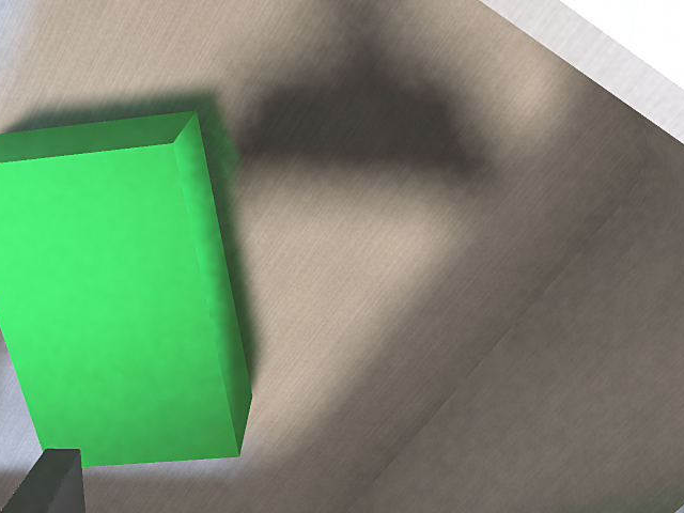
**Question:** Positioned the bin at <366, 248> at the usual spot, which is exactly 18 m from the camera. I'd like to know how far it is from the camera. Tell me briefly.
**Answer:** It looks closer to 18.4 cm, so I'd double-check that 18 m.

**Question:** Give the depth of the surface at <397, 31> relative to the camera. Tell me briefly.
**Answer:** I'd say 16.3 cm.

